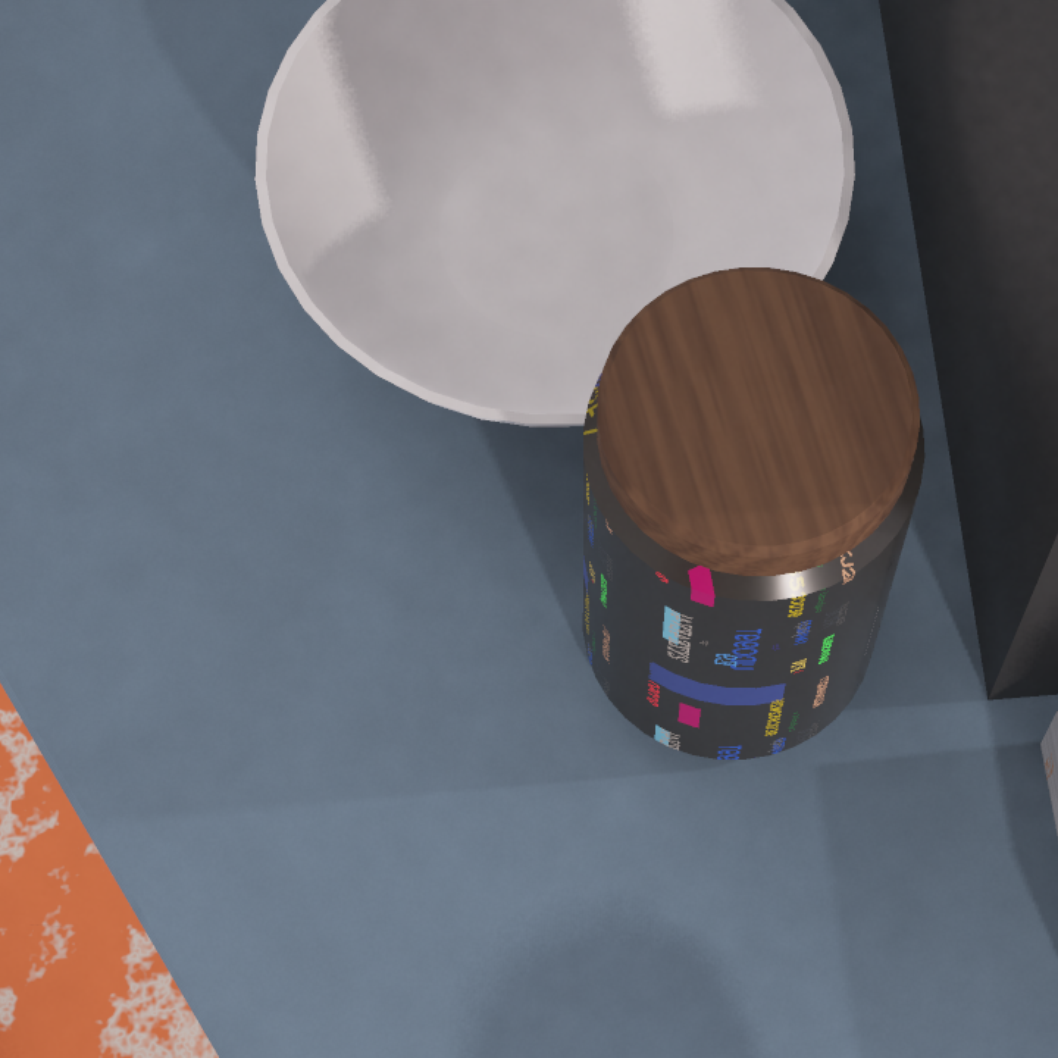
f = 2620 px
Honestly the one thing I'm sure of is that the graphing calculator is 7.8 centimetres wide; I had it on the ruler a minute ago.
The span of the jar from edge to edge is 7.7 centimetres.
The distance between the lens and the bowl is 78.2 centimetres.
